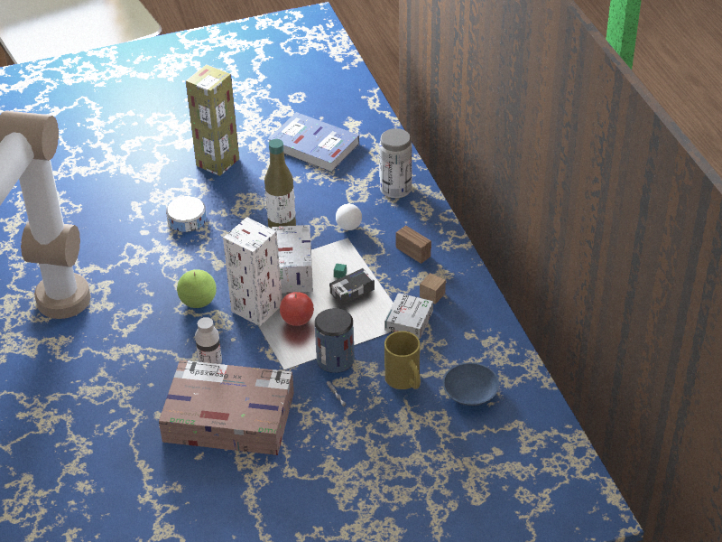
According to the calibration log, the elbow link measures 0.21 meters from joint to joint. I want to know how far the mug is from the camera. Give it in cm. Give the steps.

Actual size ≈ 6.4 cm
Opposite edges: (384, 359), (419, 359)
Apparent size = 419 − 384 = 35 px
Focal length ≈ 1410 px
Depth = focal length × actual size ÷ apparent size = 1410 × 6.4 ÷ 35 = 257.8 cm
